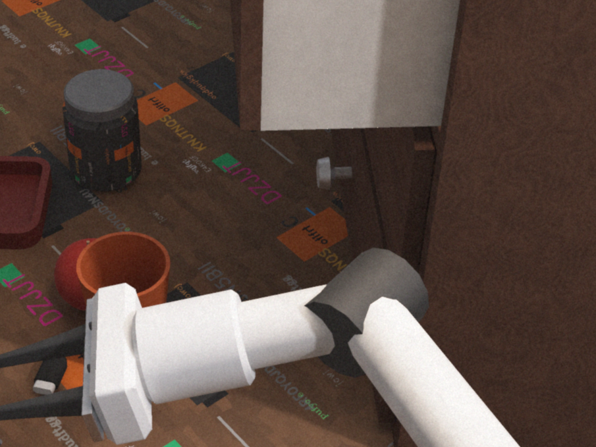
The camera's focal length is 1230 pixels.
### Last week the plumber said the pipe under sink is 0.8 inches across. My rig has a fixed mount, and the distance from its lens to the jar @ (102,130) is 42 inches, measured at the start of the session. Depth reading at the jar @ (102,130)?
42 inches

